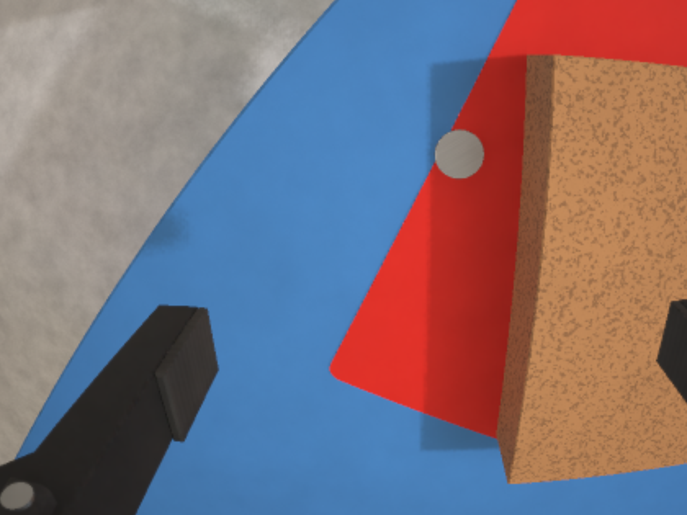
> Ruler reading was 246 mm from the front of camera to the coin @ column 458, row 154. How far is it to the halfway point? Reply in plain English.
That comes to 123 mm.
